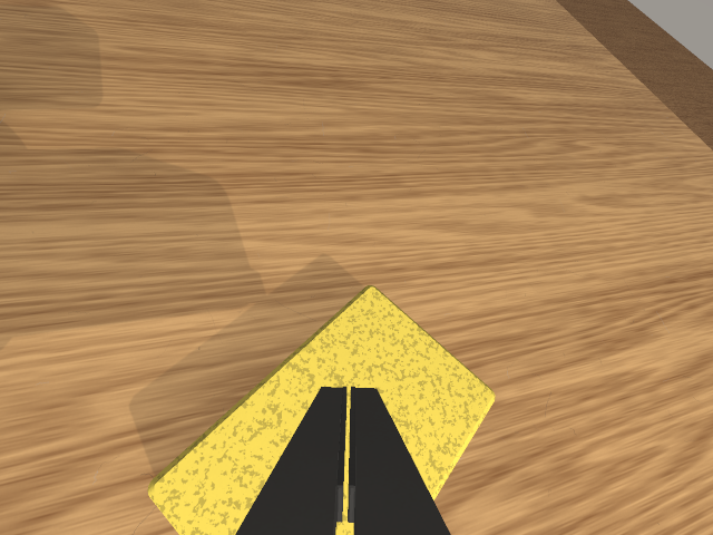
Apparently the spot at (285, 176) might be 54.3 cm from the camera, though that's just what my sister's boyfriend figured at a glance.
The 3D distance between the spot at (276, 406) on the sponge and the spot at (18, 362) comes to 10.3 cm.
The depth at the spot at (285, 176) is 23.4 cm.
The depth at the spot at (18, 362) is 14.7 cm.
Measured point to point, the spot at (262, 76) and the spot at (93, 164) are 13.6 cm apart.
